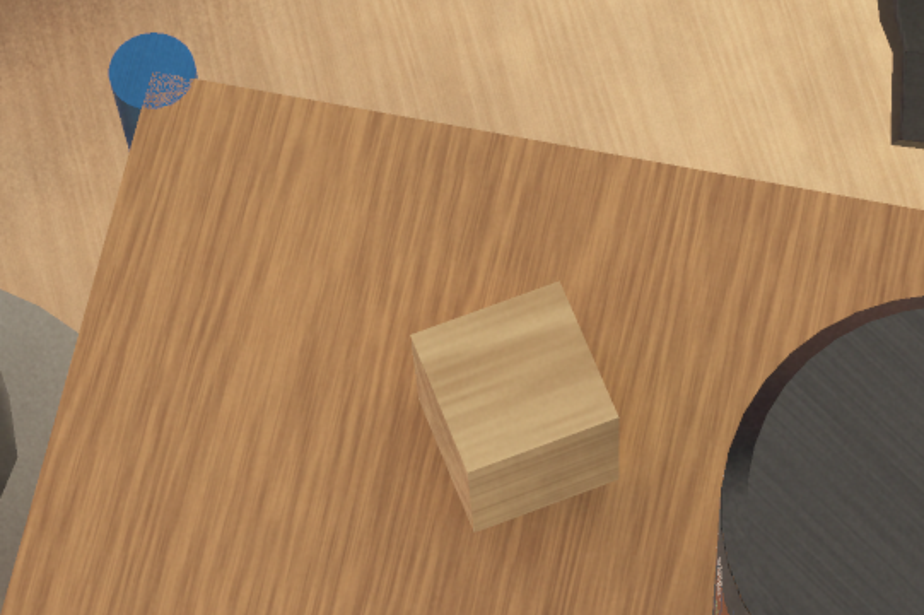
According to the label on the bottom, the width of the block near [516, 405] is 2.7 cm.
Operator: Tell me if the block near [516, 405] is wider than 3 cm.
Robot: no
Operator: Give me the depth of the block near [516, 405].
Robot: 50 cm
